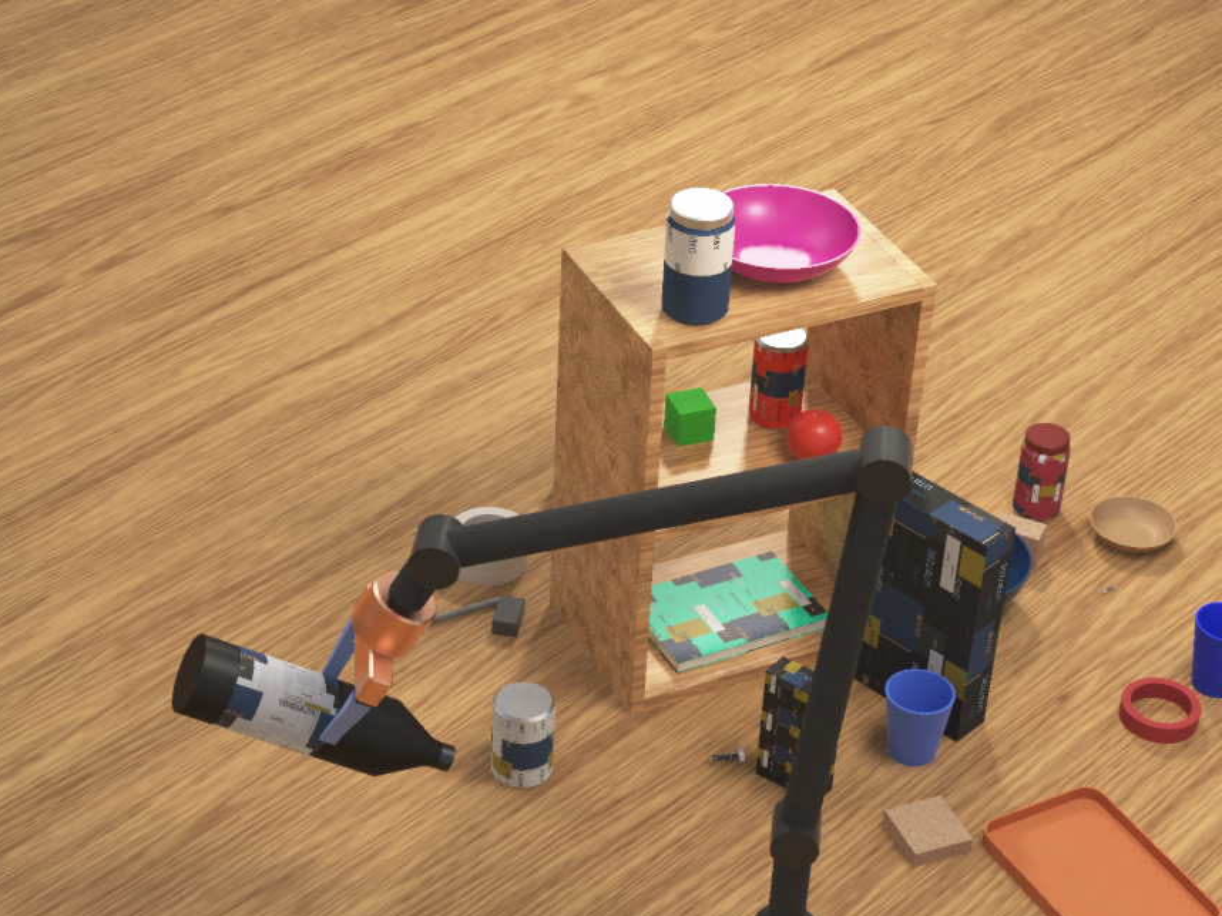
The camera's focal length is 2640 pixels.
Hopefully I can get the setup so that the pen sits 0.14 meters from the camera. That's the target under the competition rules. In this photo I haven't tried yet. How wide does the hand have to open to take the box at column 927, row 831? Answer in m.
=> 0.08 meters.
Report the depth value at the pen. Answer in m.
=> 3.41 meters.
